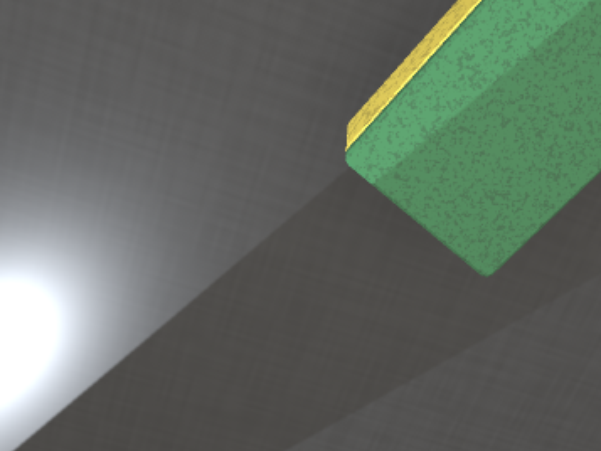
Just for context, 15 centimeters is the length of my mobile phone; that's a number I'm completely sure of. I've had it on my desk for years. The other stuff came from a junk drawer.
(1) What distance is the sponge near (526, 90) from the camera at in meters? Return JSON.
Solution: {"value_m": 0.169}
